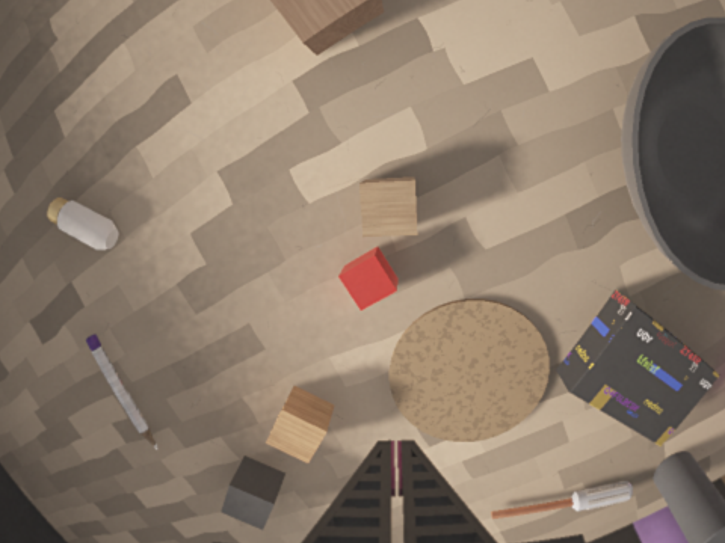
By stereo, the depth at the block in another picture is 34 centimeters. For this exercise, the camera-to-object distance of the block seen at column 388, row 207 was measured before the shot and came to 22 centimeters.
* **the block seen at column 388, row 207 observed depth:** 22 centimeters
